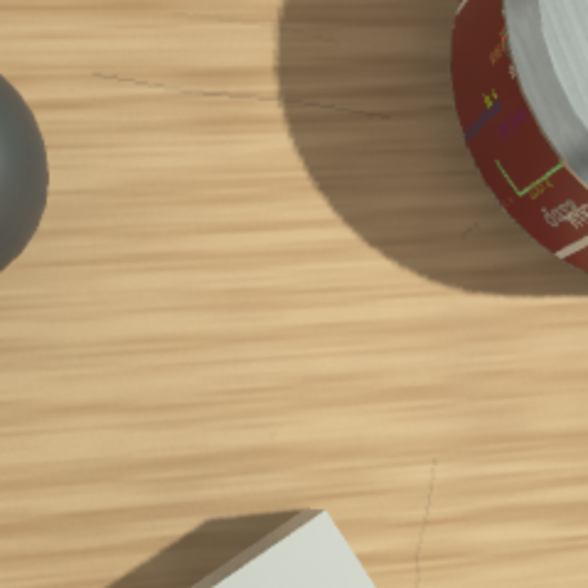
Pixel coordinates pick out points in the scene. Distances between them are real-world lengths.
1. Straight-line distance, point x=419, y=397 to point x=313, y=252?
34 mm
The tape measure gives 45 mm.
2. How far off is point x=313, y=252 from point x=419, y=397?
45 mm
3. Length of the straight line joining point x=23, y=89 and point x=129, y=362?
71 mm
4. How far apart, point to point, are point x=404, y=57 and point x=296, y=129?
35 mm
